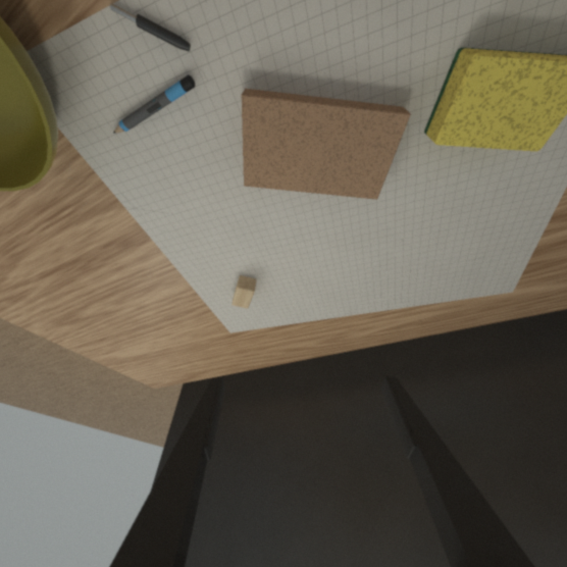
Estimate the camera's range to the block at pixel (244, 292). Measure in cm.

36.8 cm

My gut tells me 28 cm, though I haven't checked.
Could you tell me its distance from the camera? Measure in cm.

36.8 cm

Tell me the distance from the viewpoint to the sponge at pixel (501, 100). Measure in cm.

19 cm

